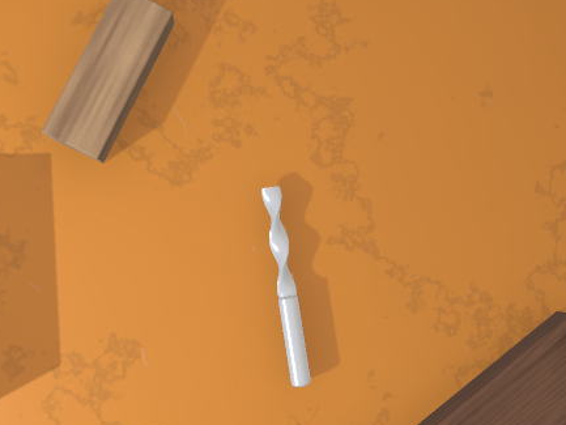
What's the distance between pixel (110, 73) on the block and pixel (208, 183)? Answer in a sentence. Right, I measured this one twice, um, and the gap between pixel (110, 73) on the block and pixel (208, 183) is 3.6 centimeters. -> The segment joining pixel (110, 73) on the block and pixel (208, 183) has a length of 3.6 centimeters.
